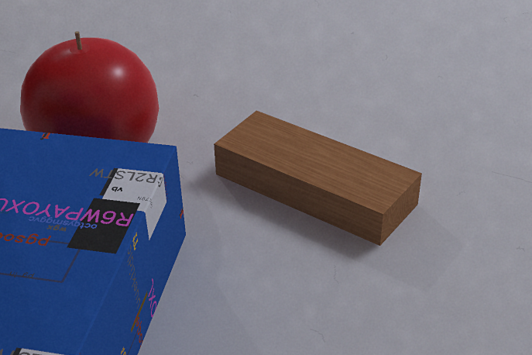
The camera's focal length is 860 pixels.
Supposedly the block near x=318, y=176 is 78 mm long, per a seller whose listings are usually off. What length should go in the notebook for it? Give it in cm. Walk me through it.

Depth ≈ 48.6 cm
Endpoints: (219, 140), (409, 212)
Size in pixels = √((409 - 219)² + (212 - 140)²) = 203 px
Actual size = depth × size in pixels / focal length = 48.6 × 203 / 860 = 11.5 cm
